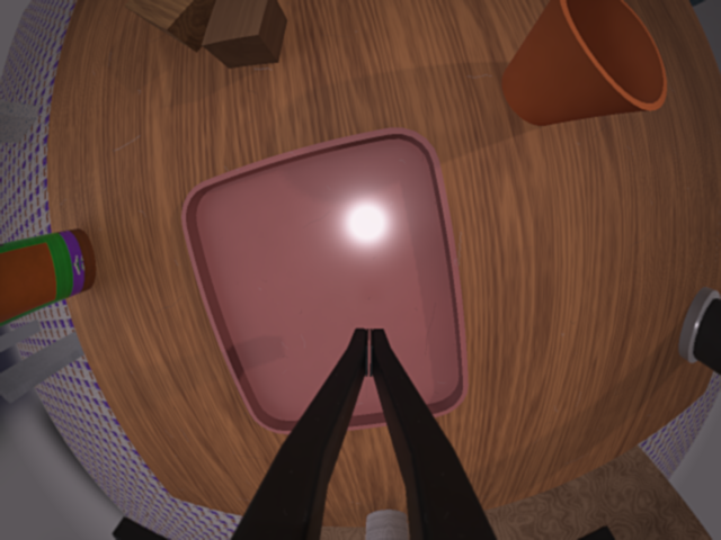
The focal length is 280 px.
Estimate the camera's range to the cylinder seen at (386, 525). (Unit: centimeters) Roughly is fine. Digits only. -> 20
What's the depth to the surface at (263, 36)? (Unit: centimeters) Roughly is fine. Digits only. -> 11
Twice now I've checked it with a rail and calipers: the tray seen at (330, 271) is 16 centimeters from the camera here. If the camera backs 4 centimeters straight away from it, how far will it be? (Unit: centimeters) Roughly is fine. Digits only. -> 20
